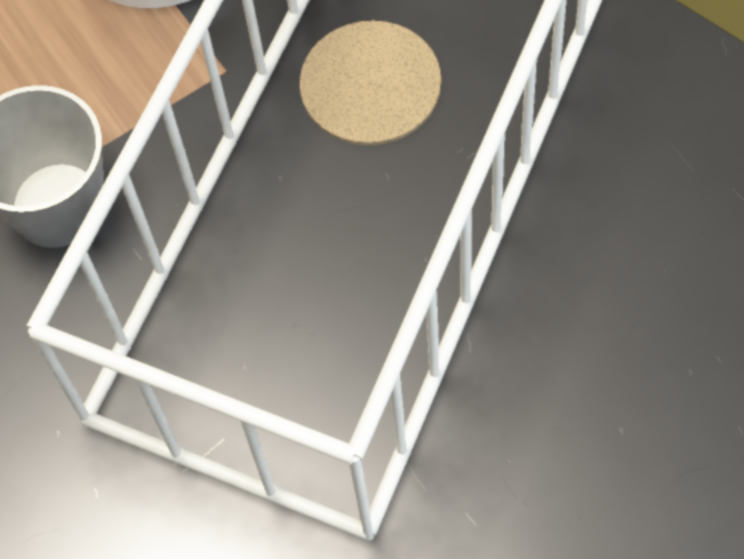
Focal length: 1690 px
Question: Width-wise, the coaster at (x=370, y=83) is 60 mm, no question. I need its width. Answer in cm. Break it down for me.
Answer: Actual size: about 6.0 cm (given)
There's nothing to calculate: the width is 6.0 cm.
